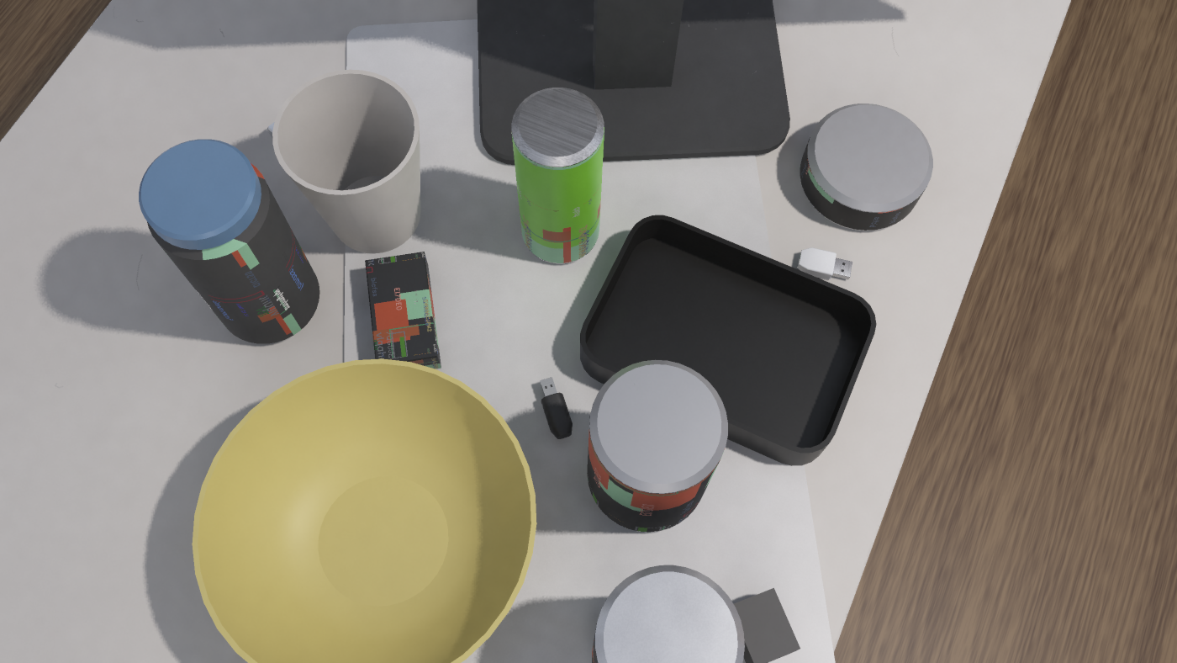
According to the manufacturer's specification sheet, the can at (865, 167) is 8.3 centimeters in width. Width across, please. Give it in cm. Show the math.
Real span = 8.3 cm (given)
Answer: 8.3 cm
